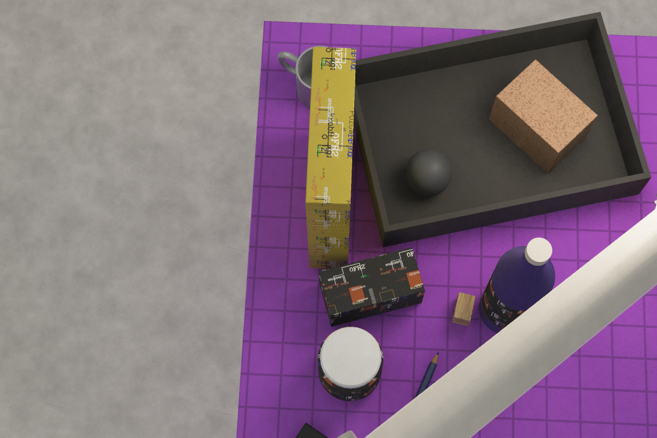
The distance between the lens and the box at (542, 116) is 1.77 meters.
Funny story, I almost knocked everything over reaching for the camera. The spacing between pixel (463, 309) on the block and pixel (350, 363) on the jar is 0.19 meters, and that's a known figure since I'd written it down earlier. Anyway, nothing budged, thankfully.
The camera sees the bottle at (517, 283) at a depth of 1.54 meters.
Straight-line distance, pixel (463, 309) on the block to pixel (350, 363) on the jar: 0.19 meters.
